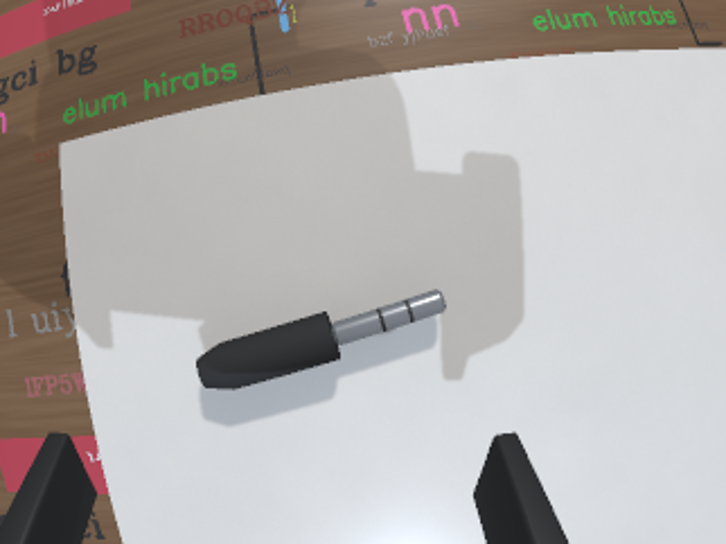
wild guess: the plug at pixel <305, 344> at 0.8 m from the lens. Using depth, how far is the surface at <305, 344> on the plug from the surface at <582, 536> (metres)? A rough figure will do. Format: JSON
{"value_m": 0.11}
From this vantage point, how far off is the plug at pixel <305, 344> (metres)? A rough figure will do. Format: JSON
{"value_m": 0.12}
